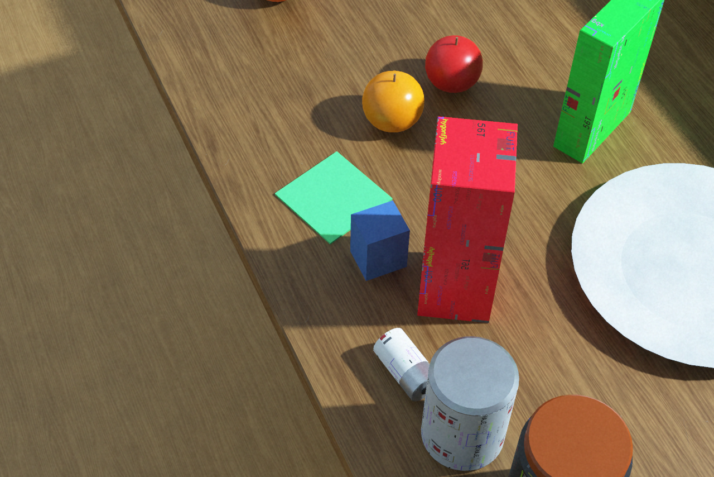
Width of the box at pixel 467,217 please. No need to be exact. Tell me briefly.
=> Something like 7 cm.
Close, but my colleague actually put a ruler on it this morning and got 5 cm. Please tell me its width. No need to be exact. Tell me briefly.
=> 5 cm
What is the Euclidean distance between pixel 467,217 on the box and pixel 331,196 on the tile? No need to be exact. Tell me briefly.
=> Straight line: 18 cm.
